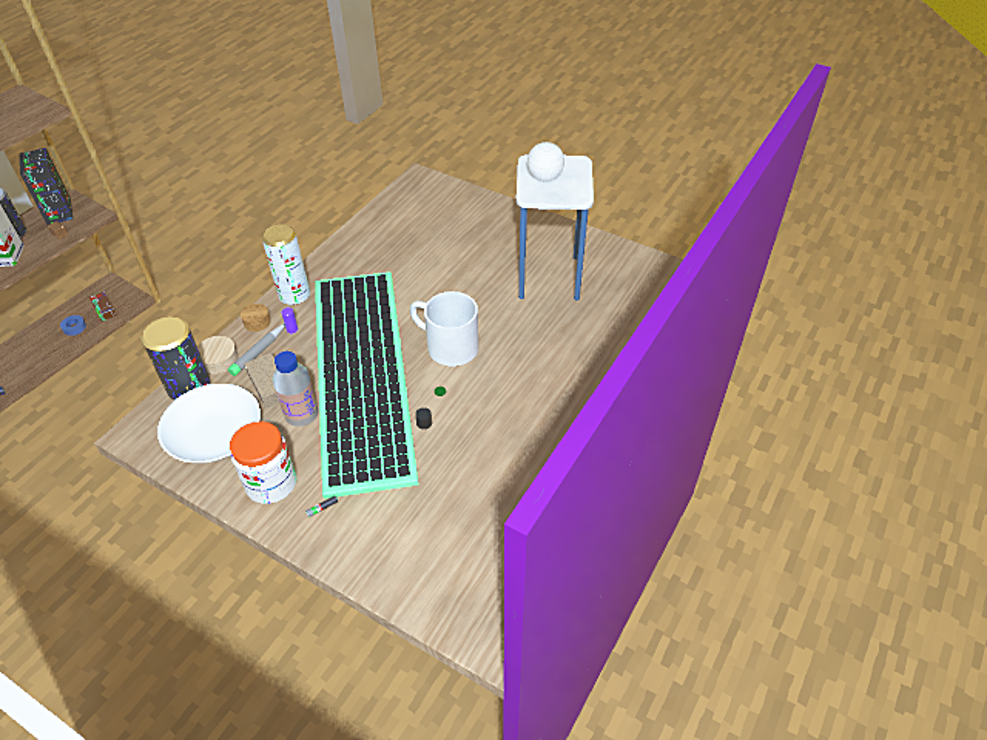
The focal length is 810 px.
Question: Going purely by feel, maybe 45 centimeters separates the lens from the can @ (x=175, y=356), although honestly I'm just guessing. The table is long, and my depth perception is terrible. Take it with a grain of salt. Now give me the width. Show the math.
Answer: Depth: about 115.9 cm
Endpoints: (154, 365), (196, 346)
Span in pixels = sqrt((196 - 154)^2 + (365 - 346)^2) = 46 px
Actual span = depth * span in pixels / focal length = 115.9 * 46 / 810 = 6.6 cm
